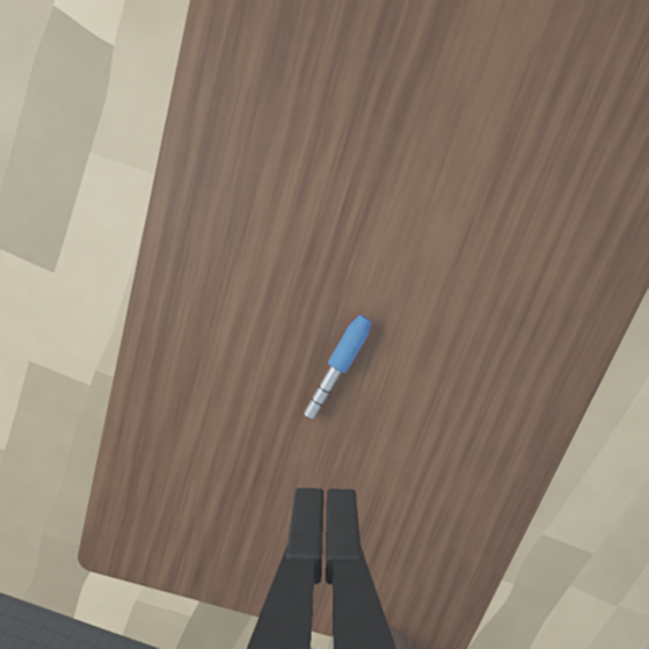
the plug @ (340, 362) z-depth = 18.4 cm
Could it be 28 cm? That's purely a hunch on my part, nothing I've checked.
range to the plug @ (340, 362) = 18.4 cm
